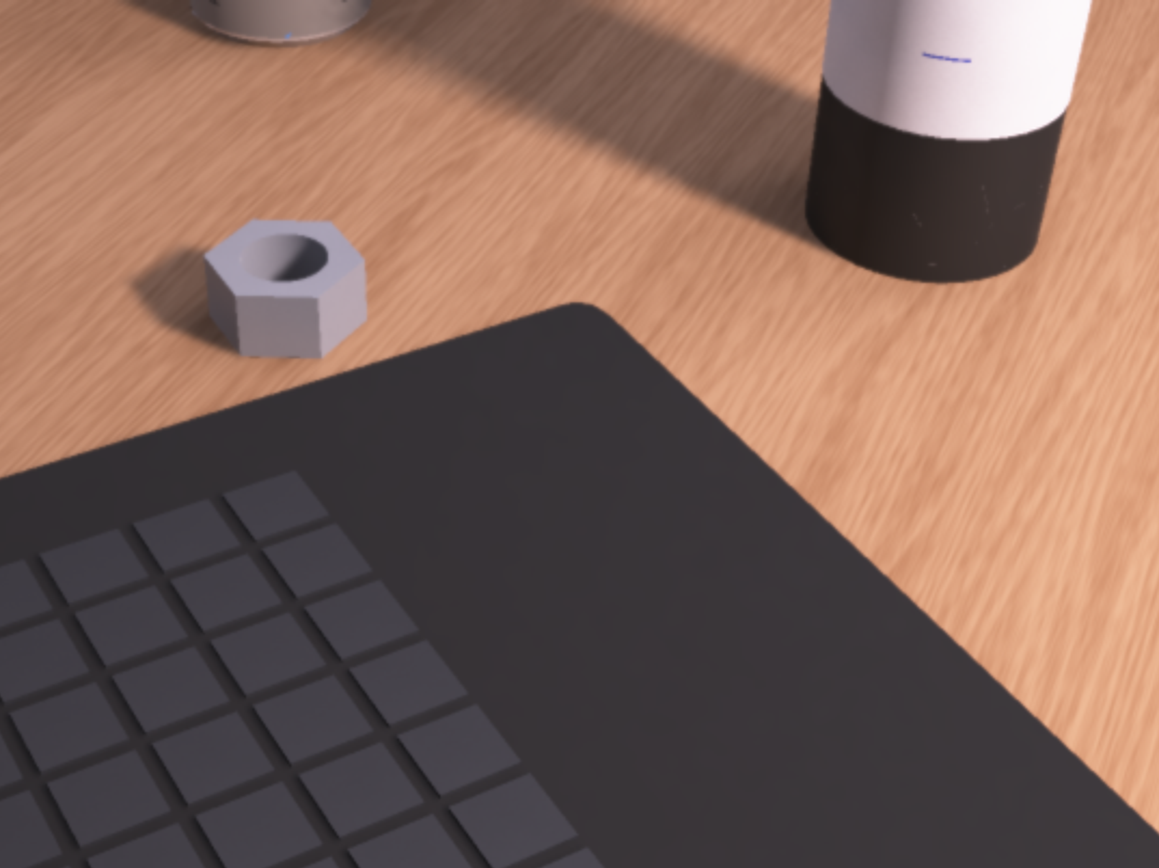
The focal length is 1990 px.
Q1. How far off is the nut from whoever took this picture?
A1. About 44.7 centimeters

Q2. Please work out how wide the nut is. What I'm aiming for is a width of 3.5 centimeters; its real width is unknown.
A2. About 3.6 centimeters

